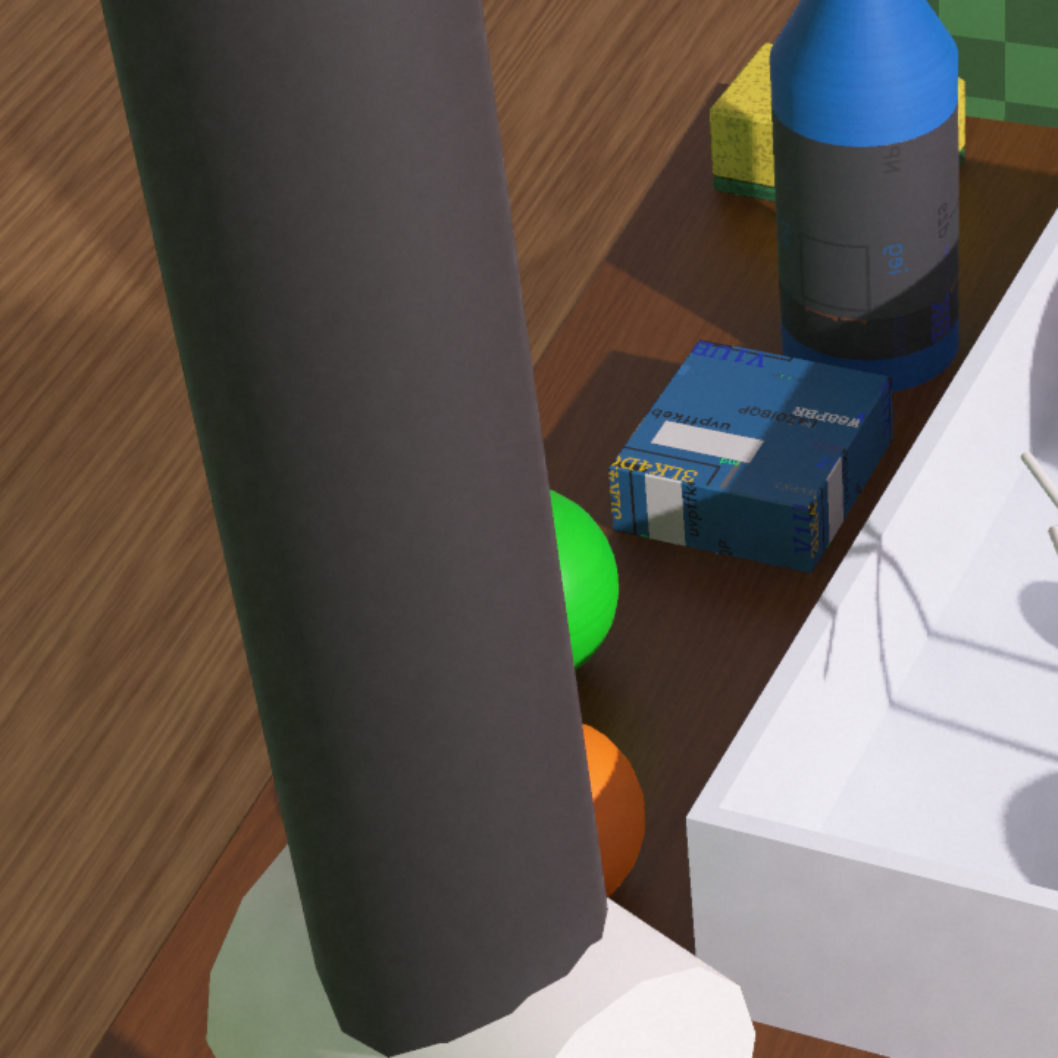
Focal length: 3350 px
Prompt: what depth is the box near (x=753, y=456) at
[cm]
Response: around 114.4 centimeters

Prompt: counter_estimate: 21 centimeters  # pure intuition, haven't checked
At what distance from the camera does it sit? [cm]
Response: around 114.4 centimeters

